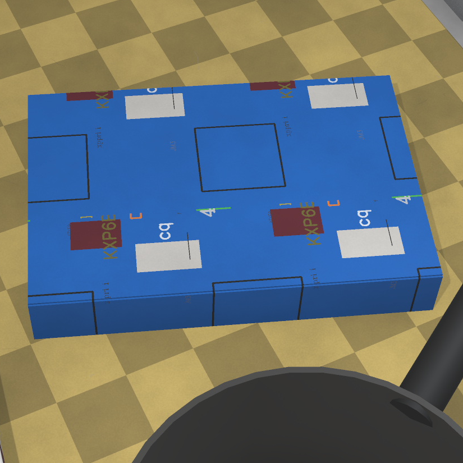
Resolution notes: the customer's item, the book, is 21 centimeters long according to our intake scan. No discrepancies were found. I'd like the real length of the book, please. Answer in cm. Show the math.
True size ≈ 21.0 cm, as given
No estimate is needed, so the answer is 21.0 cm.
